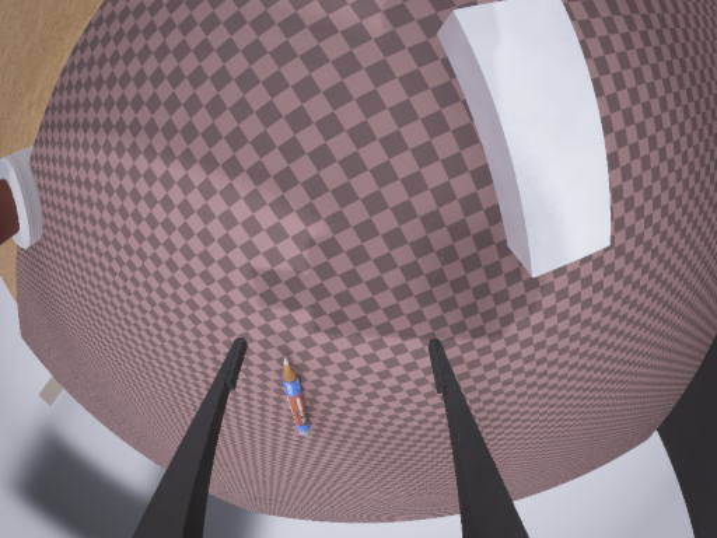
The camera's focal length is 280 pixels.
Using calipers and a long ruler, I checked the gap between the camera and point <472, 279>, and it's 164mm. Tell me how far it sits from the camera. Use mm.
164
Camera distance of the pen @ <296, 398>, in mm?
225
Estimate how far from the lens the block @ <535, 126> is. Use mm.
85
